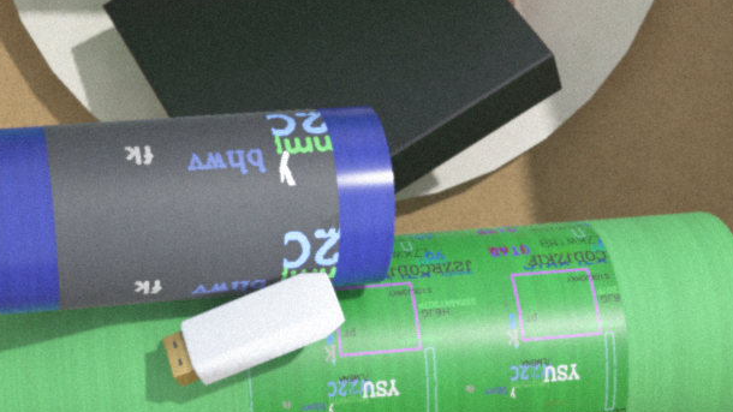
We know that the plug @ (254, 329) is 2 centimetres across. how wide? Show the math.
Physical size = 2.0 cm (from the question)
So the width is 2.0 cm.
